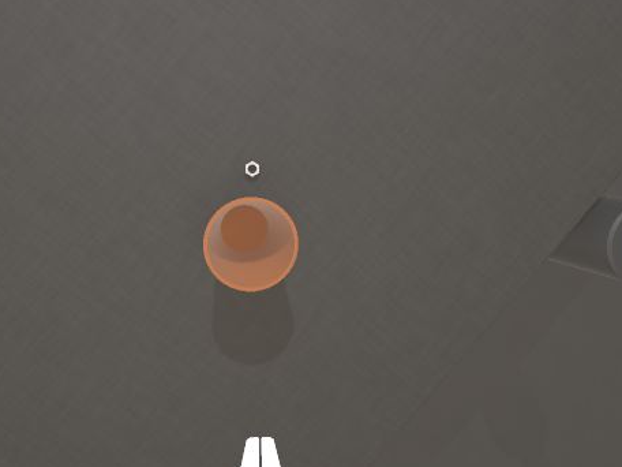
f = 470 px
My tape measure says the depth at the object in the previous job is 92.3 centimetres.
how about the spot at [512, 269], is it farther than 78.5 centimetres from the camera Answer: no
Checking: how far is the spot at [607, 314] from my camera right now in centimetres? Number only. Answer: 128.5
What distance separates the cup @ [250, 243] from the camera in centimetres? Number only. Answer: 46.1
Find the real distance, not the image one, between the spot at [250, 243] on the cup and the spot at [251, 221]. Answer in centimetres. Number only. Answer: 2.2
